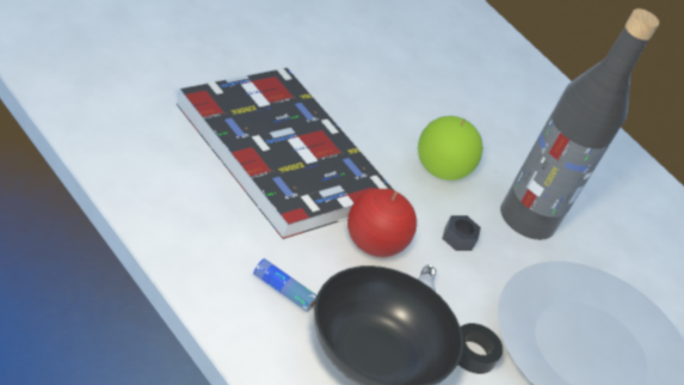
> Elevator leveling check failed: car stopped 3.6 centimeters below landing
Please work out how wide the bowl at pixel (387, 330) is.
about 15.4 centimeters
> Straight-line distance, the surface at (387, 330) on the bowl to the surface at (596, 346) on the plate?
about 25.3 centimeters
